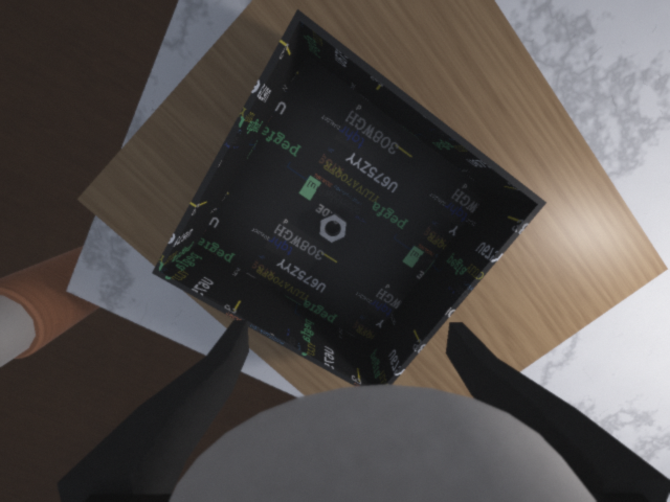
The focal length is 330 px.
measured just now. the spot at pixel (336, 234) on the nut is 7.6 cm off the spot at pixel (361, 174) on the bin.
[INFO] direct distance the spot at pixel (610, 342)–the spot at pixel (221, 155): 55.3 cm
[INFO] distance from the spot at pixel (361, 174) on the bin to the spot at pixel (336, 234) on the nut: 7.6 cm
